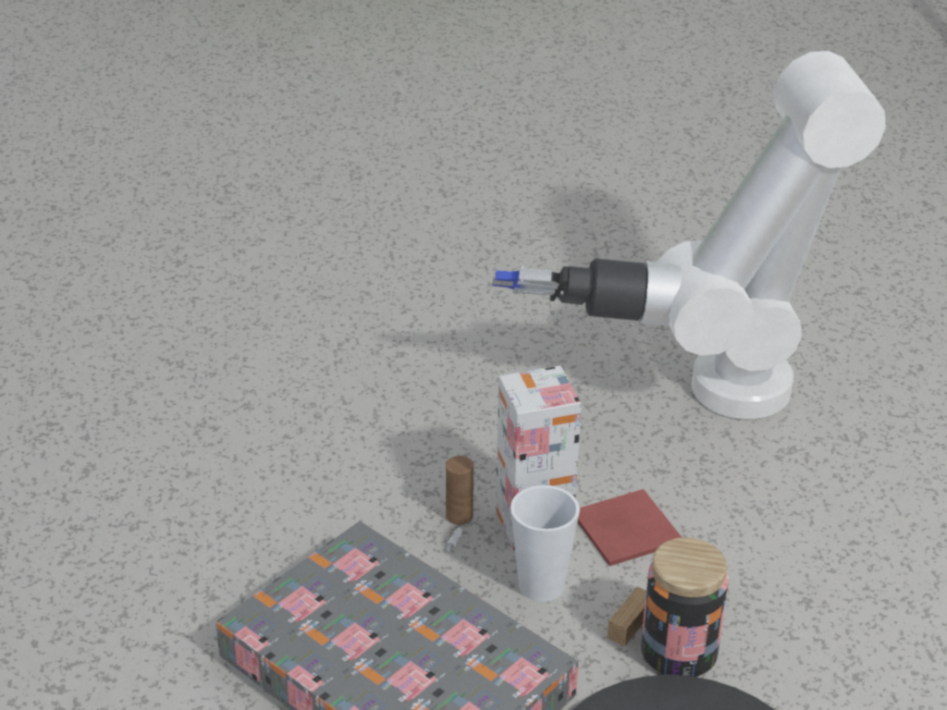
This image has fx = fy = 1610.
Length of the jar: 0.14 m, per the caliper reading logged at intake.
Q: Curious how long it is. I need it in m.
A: 0.14 m
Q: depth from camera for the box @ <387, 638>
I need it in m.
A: 1.62 m
